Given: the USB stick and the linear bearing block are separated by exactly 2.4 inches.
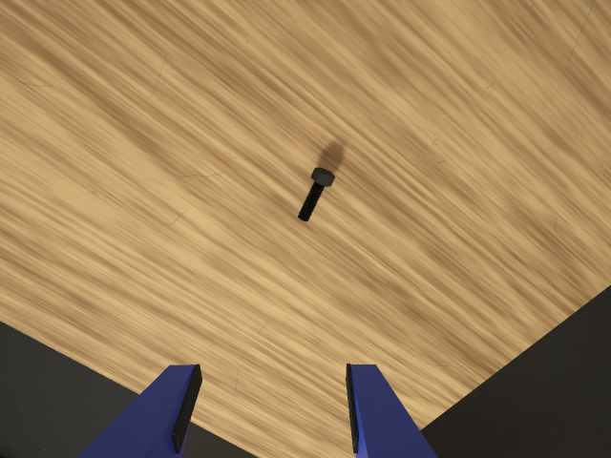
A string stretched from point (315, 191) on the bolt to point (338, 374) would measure 6.3 inches.
